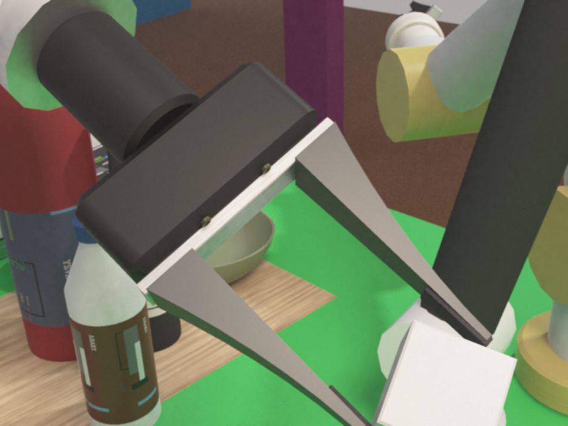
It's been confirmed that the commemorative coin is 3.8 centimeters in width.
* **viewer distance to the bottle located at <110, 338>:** 57.3 centimeters
